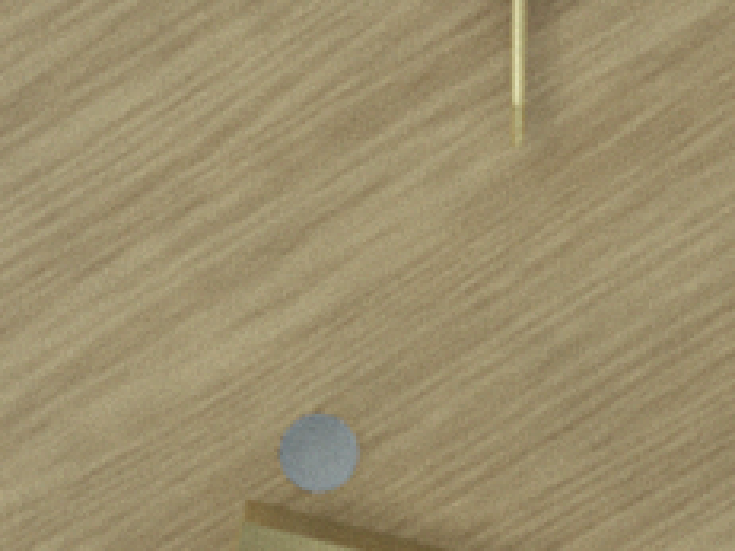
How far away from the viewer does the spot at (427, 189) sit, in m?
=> 0.295 m.
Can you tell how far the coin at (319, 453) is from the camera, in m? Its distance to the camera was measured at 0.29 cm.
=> About 0.294 m, going by the photo. Is 0.29 cm a typo?
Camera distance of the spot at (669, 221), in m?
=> 0.302 m.
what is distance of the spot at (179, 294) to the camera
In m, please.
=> 0.291 m.
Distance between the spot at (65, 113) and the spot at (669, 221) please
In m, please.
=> 0.154 m.
